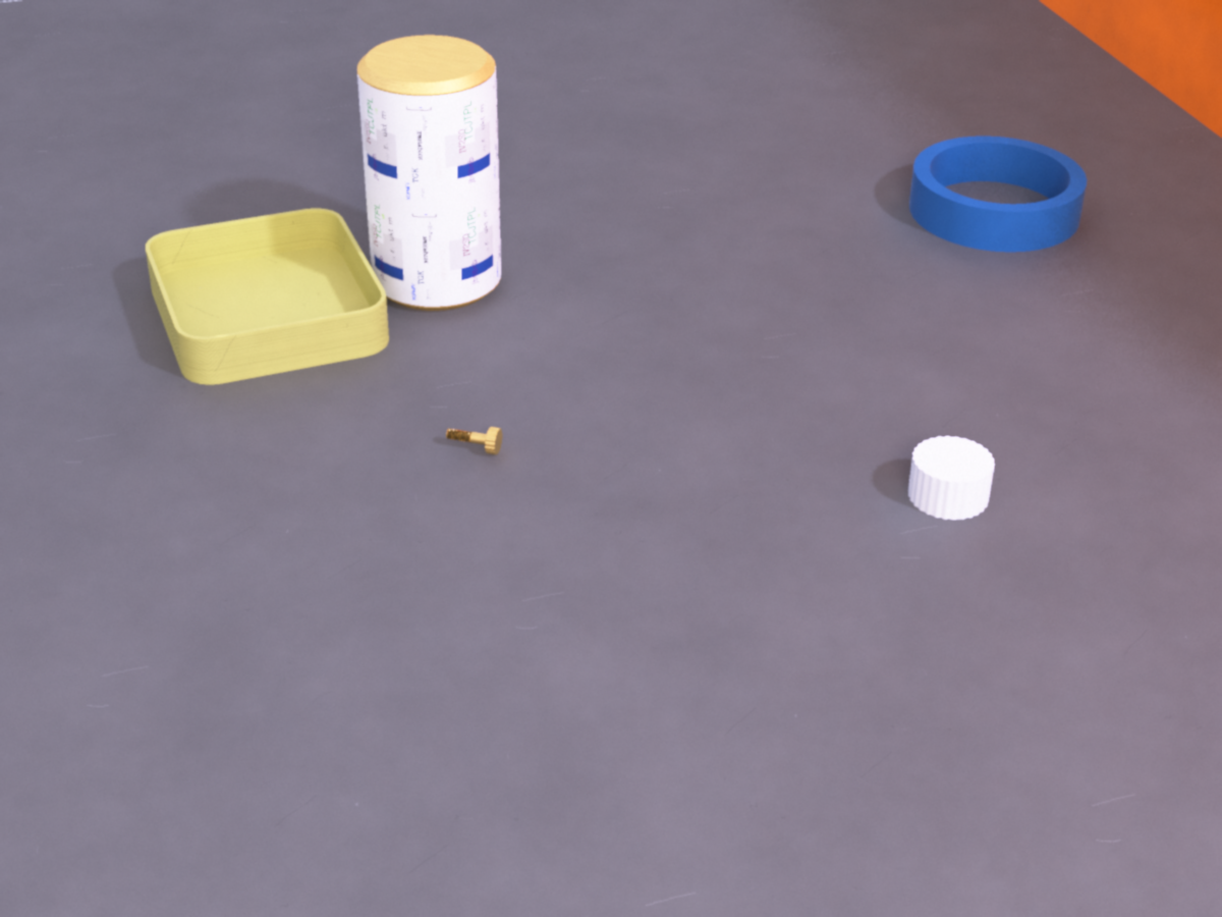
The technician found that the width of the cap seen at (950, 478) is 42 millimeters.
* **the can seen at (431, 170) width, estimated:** 81 millimeters.
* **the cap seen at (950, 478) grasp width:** 42 millimeters.
